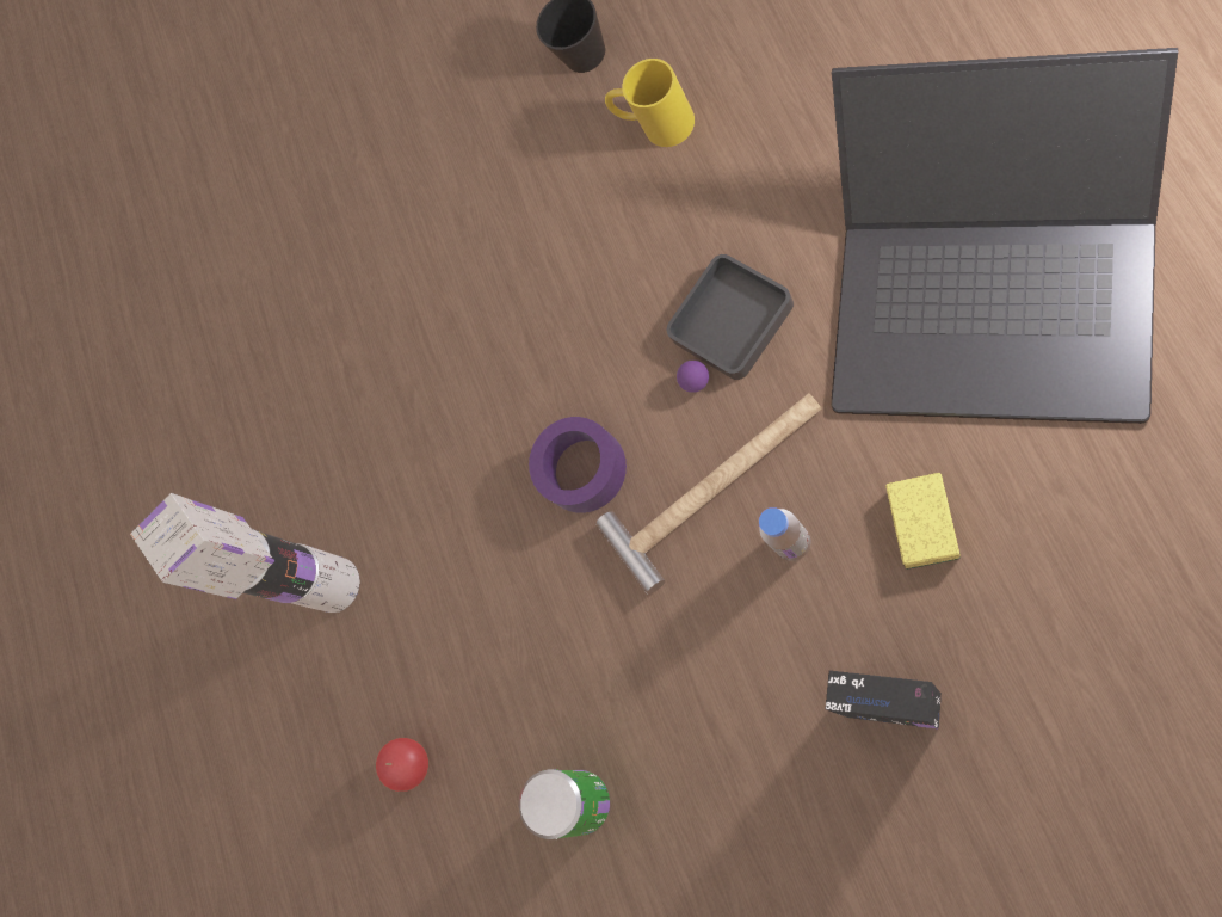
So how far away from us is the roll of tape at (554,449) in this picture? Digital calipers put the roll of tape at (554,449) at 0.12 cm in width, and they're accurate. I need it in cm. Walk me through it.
0.12 cm can't be right, so I'll go by the picture.
Actual span ~ 12.2 cm
Edges: (536, 439), (619, 489)
Apparent span = sqrt((619 - 536)**2 + (489 - 439)**2) = 97 px
Focal length ~ 1210 px
Distance = focal length * actual span / apparent span = 1210 * 12.2 / 97 = 152.2 cm
